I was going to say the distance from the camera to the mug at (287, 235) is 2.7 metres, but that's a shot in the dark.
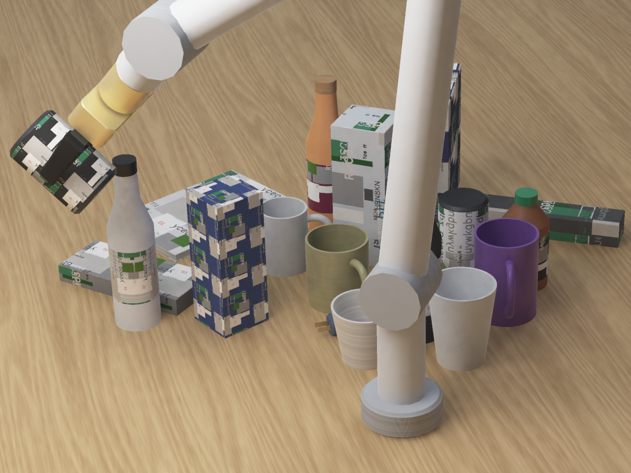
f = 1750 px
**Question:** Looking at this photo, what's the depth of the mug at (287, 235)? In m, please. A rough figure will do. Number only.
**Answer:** 2.3

